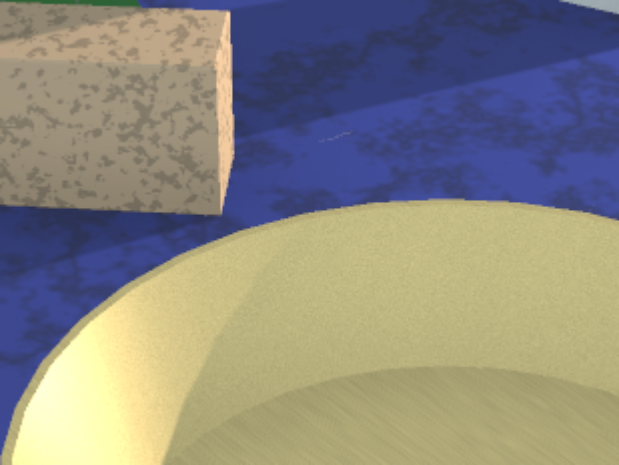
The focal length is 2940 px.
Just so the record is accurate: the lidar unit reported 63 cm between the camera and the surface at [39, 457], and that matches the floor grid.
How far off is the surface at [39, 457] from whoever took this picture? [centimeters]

63 cm

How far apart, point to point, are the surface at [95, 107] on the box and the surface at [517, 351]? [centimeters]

around 12.7 cm

